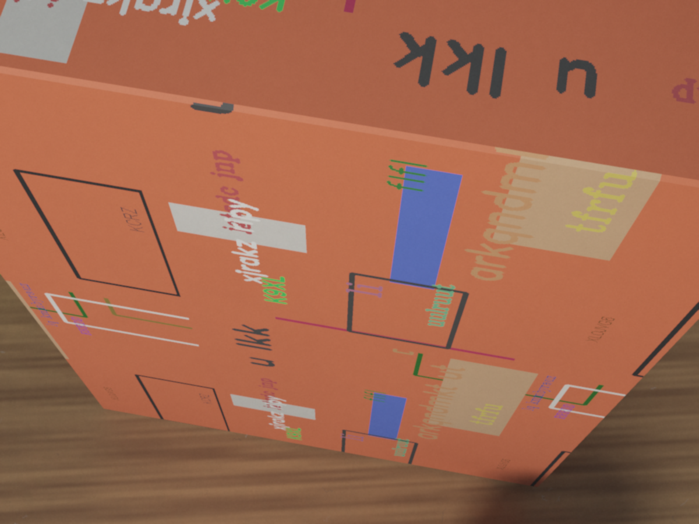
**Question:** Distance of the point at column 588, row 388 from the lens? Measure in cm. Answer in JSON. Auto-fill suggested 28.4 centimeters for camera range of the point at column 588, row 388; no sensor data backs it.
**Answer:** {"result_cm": 25.2}

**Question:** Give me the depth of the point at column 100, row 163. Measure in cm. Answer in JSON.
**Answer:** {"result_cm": 18.6}

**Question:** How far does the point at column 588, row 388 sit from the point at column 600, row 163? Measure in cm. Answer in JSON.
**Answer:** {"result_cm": 10.7}

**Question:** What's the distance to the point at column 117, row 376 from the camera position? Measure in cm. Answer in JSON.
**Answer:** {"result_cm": 32.2}

